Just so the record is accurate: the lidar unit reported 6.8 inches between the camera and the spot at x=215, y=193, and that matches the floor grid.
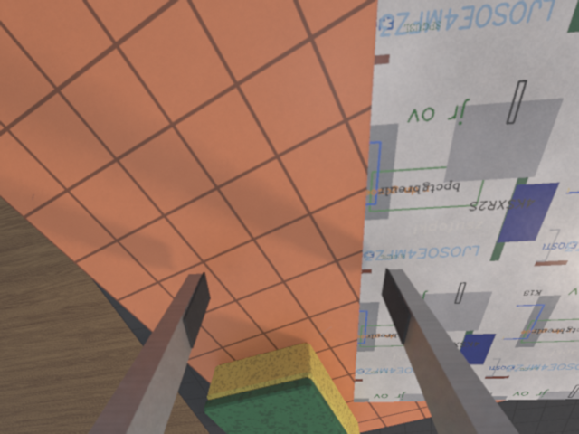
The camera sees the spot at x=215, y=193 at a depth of 6.8 inches.
